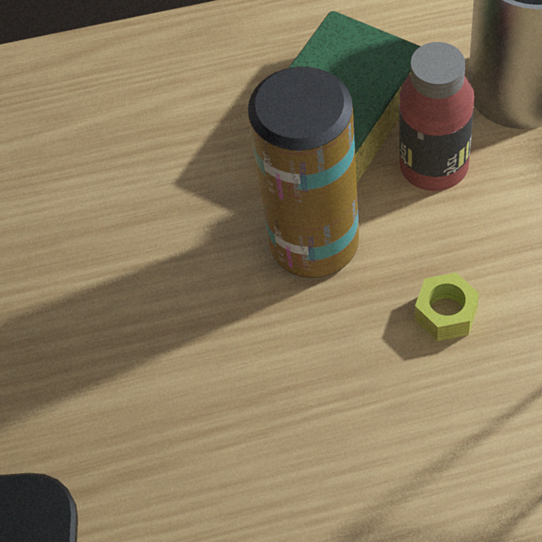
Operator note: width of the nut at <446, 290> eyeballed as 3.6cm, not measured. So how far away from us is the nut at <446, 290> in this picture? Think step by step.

True size: about 3.3 cm
Endpoints: (418, 297), (474, 315)
Apparent size = sqrt((474 - 418)^2 + (315 - 297)^2) = 59 px
Focal length: about 1330 px
Distance = focal length * true size / apparent size = 1330 * 3.3 / 59 = 74.4 cm
